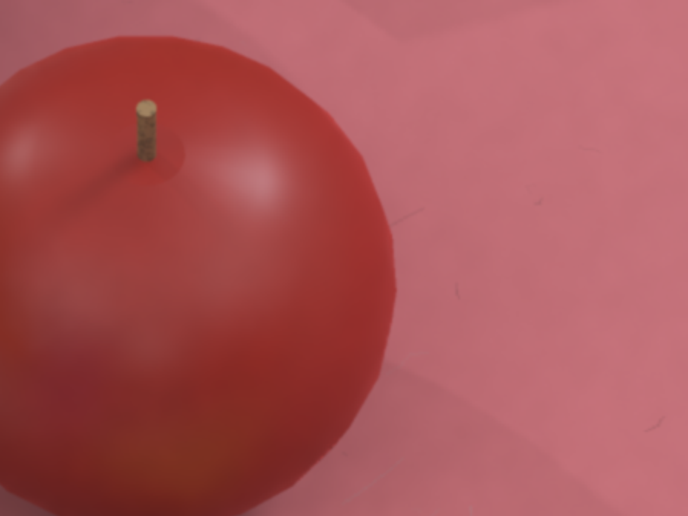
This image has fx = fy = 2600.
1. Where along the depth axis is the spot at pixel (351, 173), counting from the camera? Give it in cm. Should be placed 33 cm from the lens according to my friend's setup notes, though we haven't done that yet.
The depth at the spot at pixel (351, 173) is 35 cm.
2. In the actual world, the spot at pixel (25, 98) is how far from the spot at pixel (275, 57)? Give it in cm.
The 3D distance between the spot at pixel (25, 98) and the spot at pixel (275, 57) comes to 9 cm.
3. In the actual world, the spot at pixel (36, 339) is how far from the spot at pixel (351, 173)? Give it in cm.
Straight-line distance, the spot at pixel (36, 339) to the spot at pixel (351, 173): 5 cm.
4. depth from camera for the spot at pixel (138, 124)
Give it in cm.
The camera sees the spot at pixel (138, 124) at a depth of 33 cm.
